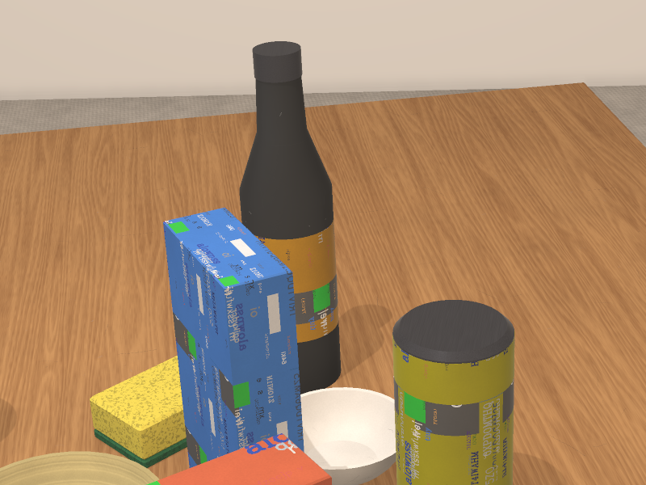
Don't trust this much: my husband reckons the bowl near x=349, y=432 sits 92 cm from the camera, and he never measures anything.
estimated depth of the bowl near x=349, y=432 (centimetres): 85.8
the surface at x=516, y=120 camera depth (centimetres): 136.2
